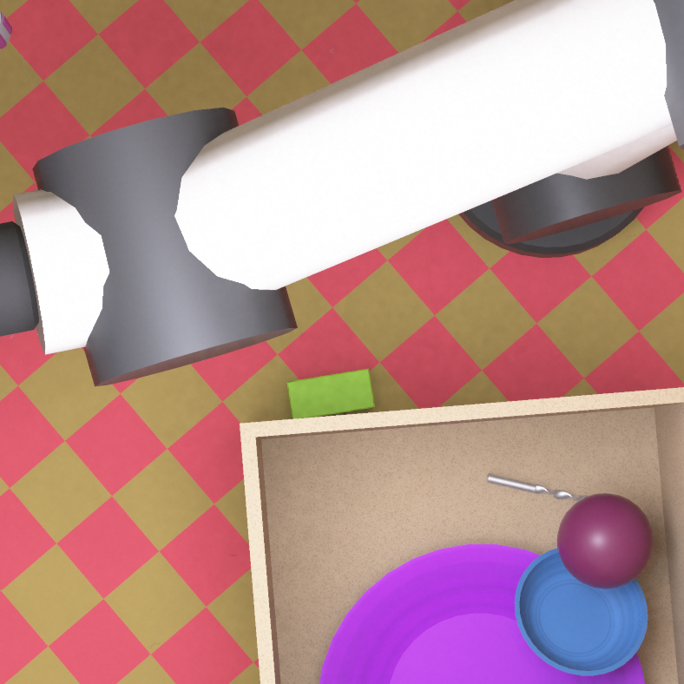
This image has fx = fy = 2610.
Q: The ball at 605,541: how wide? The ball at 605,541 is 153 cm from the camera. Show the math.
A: Depth ≈ 153.0 cm (your figure)
Endpoints: (557, 541), (653, 541)
Span in pixels = 653 - 557 = 96 px
Physical span = depth * span in pixels / focal length = 153.0 * 96 / 2610 = 5.6 cm
